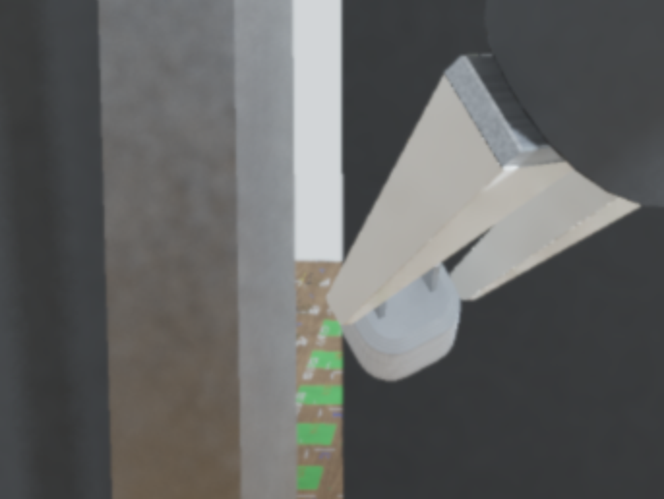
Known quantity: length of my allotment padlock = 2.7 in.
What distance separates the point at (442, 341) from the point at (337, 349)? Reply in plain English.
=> approx 157 in
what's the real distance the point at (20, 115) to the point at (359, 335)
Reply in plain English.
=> Roughly 48.9 in.
